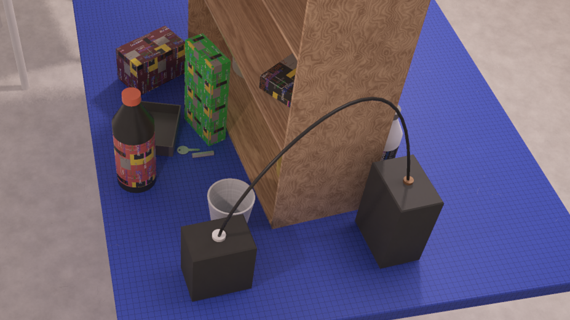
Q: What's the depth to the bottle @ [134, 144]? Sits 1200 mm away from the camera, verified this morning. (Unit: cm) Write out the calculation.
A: Depth = 120.0 cm (as stated)
No estimate is needed, so the answer is 120.0 cm.
